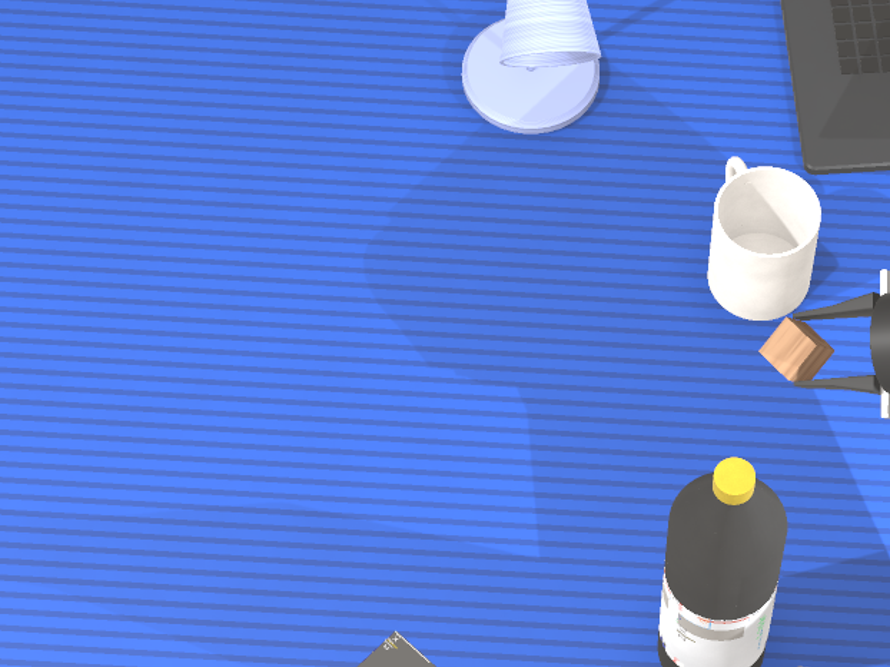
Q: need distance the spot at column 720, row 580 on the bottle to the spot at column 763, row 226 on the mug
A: about 0.49 meters
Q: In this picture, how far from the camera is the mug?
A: about 2.25 meters
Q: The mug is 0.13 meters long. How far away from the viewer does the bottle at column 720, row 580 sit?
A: about 1.87 meters
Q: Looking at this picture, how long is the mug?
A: 0.13 meters
